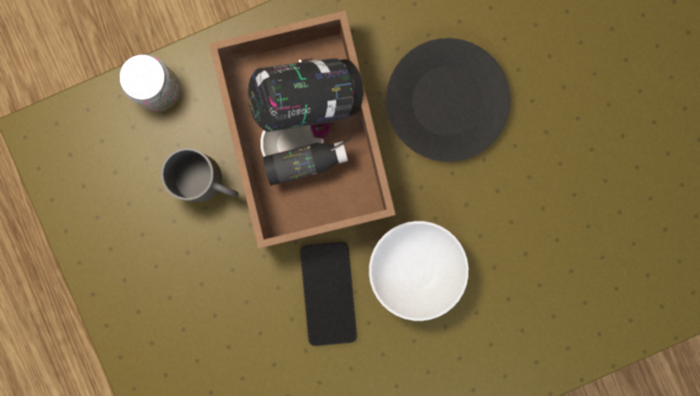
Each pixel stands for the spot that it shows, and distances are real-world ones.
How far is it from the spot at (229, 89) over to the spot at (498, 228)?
Around 0.46 meters

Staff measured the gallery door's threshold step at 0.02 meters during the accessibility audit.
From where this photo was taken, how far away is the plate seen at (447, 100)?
Around 1.69 meters

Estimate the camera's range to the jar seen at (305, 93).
Around 1.52 meters

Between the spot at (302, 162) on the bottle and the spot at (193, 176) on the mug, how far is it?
Around 0.19 meters

